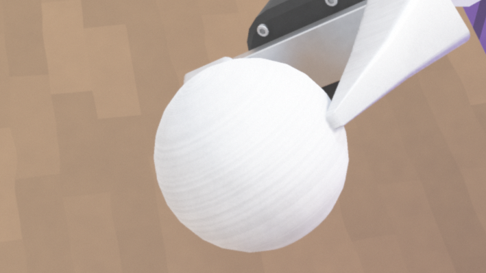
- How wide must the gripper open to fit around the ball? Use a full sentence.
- In reality, the ball is 6.1 cm wide.
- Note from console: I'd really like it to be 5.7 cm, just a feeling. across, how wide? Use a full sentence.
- The span of the ball from edge to edge is 6.1 cm.
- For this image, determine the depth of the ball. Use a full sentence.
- The distance from the camera to the ball is 36 cm.
